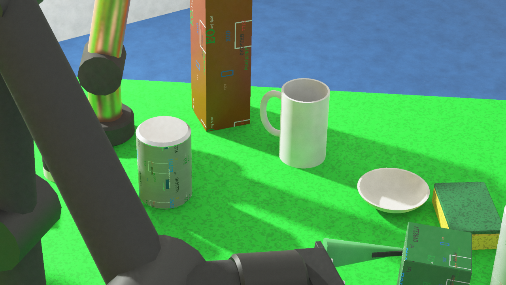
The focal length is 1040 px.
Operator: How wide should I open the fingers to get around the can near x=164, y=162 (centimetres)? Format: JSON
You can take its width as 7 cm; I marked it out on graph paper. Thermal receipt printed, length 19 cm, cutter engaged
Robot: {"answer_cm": 7}
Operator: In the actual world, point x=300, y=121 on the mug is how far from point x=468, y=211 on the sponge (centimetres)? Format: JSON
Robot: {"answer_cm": 26}
